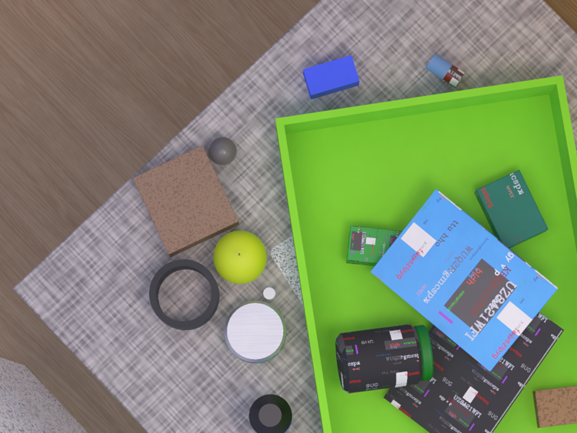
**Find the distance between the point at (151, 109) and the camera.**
3.23 metres

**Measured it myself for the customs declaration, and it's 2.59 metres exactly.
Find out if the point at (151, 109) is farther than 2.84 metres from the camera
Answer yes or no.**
No

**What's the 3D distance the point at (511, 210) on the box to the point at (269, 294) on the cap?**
0.28 metres

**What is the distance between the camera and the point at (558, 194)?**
1.99 metres

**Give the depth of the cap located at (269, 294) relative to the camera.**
1.95 metres

